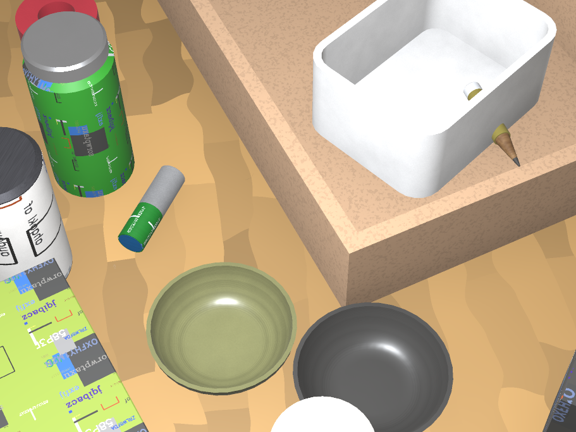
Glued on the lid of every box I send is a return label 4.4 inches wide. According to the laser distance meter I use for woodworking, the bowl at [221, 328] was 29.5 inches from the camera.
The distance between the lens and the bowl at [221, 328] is 29.5 inches.
